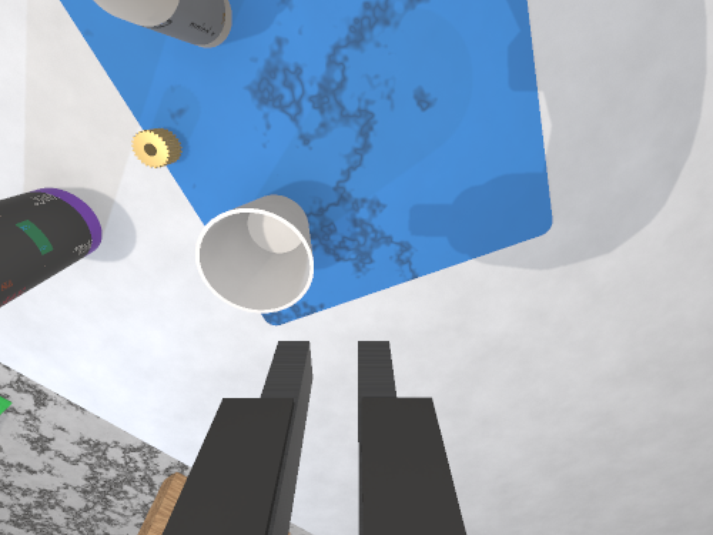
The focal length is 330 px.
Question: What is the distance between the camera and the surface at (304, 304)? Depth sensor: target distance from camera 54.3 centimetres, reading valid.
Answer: 54.3 centimetres

